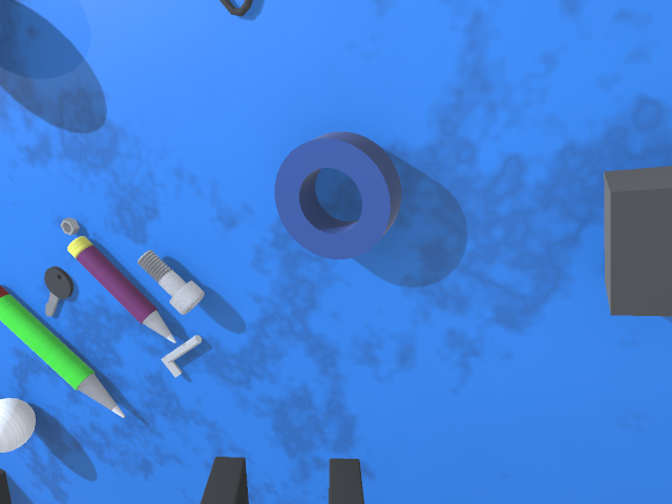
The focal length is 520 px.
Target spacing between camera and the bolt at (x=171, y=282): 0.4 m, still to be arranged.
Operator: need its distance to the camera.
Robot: 0.307 m
